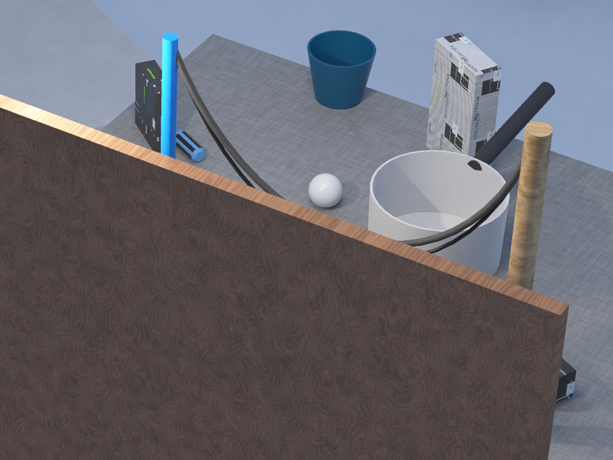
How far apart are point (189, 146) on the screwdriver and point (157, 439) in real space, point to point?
58 cm.

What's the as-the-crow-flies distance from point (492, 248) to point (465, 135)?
21 cm.

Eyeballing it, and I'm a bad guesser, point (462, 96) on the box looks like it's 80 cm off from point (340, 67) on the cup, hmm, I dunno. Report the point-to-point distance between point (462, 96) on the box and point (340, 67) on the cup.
20 cm.

